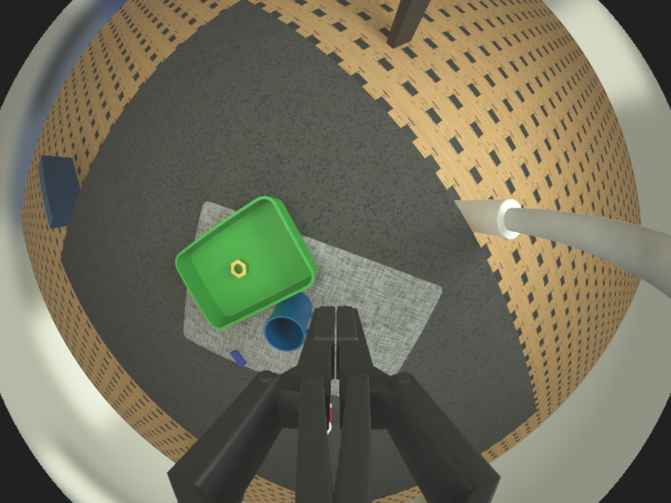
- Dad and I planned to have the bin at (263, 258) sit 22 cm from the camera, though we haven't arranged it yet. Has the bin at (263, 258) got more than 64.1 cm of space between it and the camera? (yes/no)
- No.
